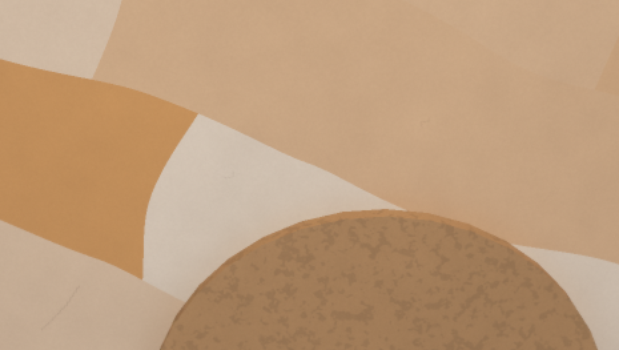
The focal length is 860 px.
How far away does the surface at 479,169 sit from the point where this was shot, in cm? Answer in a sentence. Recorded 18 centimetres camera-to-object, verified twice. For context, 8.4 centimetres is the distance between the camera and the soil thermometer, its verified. That's 18 centimetres.
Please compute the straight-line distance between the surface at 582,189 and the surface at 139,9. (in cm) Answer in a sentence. I get 9.8 centimetres.
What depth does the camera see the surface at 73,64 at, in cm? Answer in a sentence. The depth is 17.1 centimetres.
